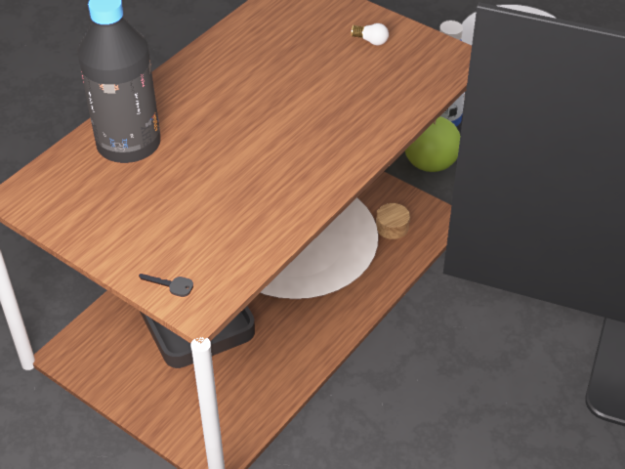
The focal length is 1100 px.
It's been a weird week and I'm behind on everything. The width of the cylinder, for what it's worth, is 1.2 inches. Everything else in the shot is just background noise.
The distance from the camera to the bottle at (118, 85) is 30.9 inches.
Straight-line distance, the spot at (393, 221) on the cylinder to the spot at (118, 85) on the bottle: 13.7 inches.
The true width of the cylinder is 1.2 inches.
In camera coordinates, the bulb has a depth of 36.5 inches.
